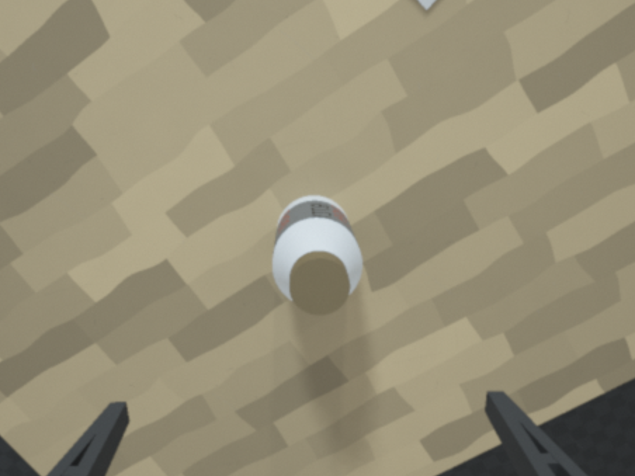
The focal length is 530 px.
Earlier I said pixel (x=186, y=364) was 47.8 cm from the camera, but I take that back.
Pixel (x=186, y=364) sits 37.9 cm from the camera.
